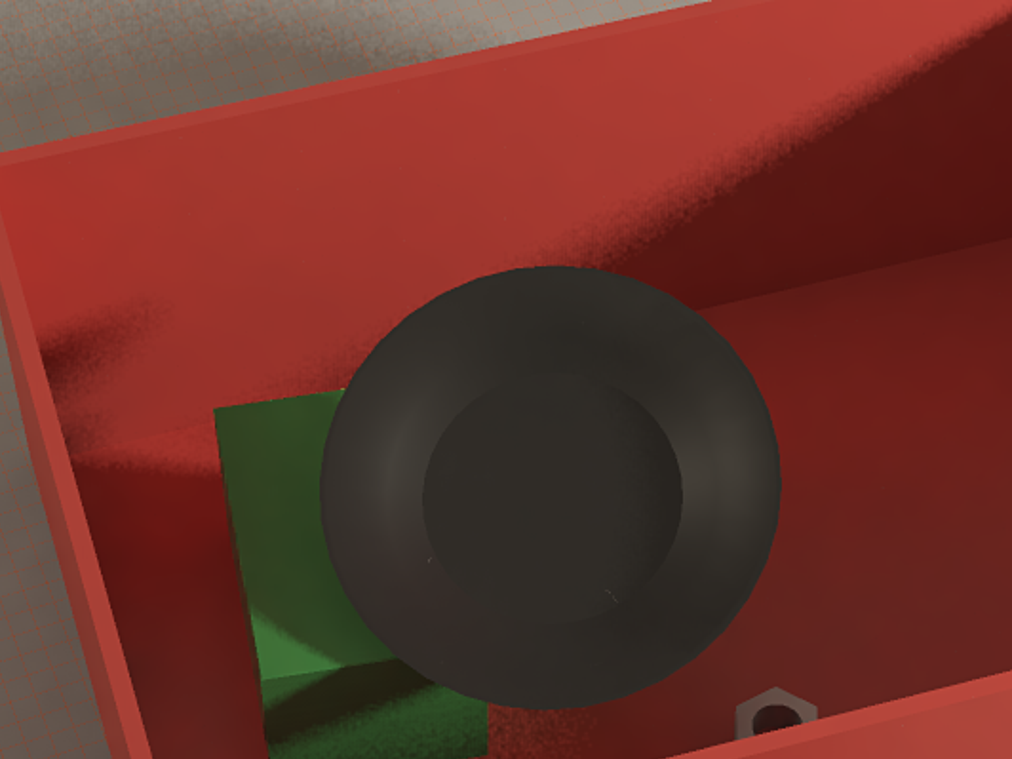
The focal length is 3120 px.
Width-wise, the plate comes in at 0.7 feet.
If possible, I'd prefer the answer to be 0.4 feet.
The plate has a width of 0.7 feet.
